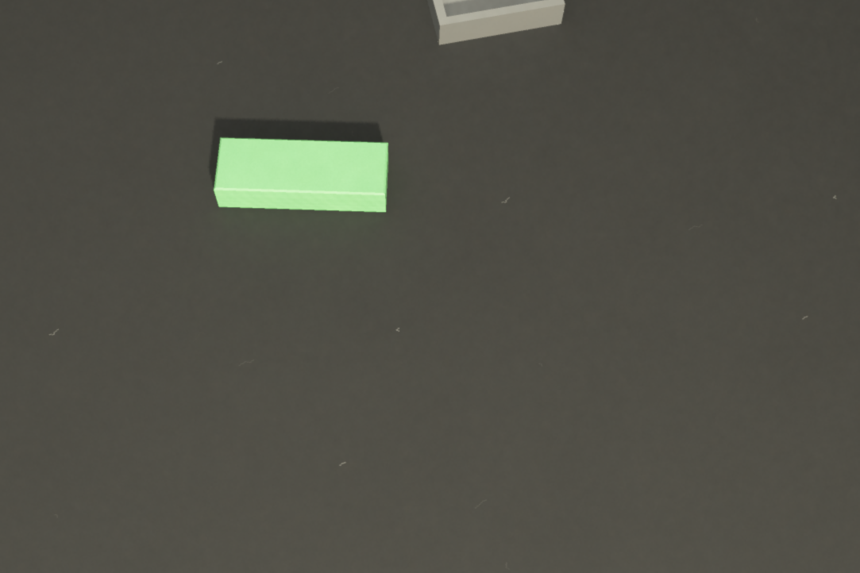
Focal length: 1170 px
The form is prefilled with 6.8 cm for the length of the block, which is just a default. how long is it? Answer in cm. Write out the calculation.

Depth ≈ 55.2 cm
Edges: (216, 171), (386, 177)
Span in the image = √((386 − 216)² + (177 − 171)²) = 170 px
Physical span = depth × span in the image ÷ focal length = 55.2 × 170 ÷ 1170 = 8.0 cm
